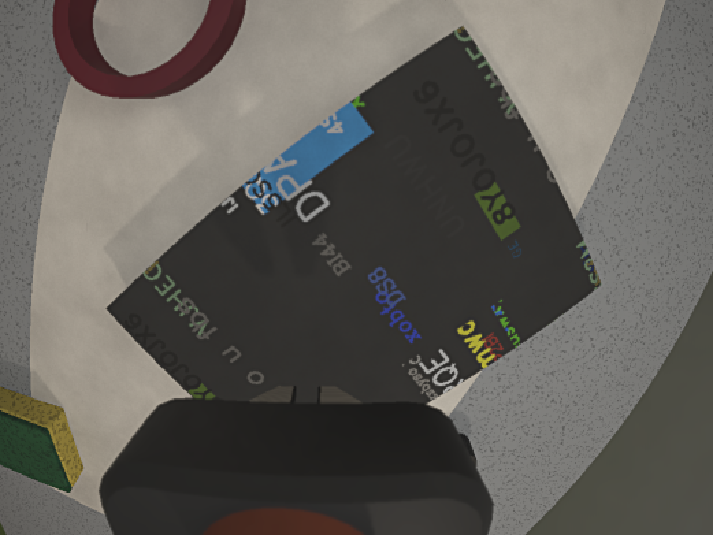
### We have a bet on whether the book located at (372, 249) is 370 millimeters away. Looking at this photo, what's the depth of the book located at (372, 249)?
185 millimeters

